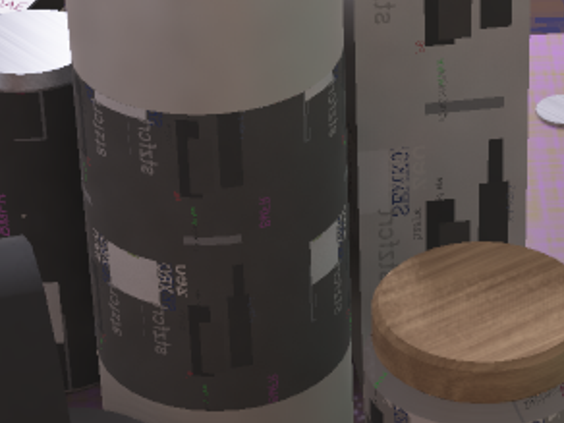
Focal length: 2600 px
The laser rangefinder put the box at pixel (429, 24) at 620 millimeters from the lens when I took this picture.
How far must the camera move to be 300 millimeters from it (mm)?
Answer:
320 millimeters
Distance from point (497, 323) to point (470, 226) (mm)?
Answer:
109 millimeters
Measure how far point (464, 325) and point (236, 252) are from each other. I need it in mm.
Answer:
77 millimeters
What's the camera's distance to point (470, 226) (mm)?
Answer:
653 millimeters
